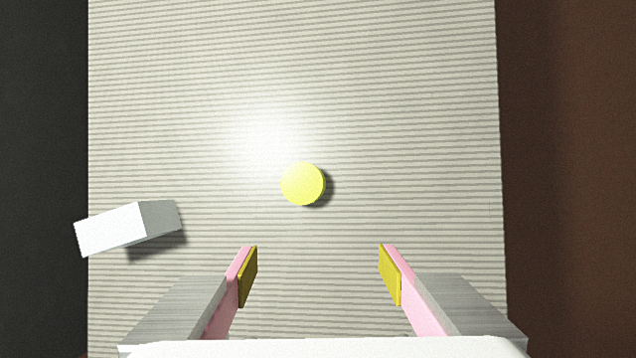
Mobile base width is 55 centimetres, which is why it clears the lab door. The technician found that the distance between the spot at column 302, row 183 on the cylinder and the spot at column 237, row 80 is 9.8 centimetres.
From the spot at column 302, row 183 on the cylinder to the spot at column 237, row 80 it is 9.8 centimetres.
